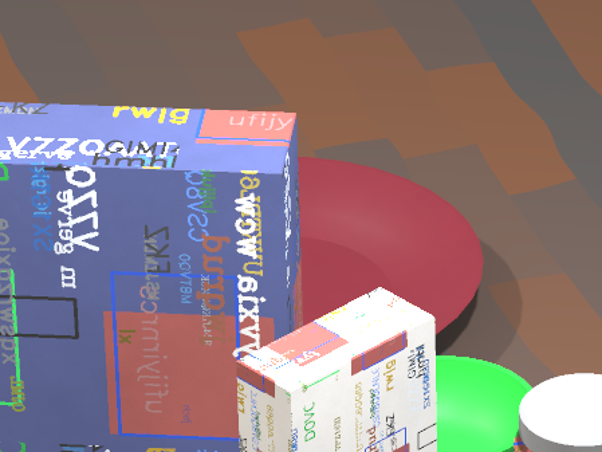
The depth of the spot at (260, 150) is 2.68 m.
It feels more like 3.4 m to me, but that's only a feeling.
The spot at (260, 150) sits 2.68 m from the camera.
